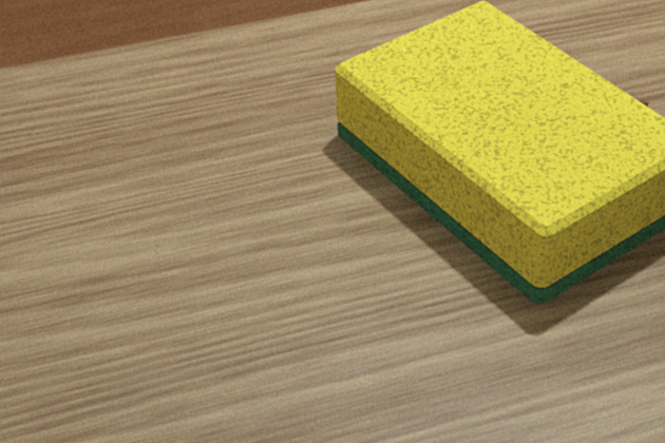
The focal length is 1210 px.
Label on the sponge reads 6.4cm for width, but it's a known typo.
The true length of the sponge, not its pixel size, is 10.7cm.
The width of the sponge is 7.2cm.
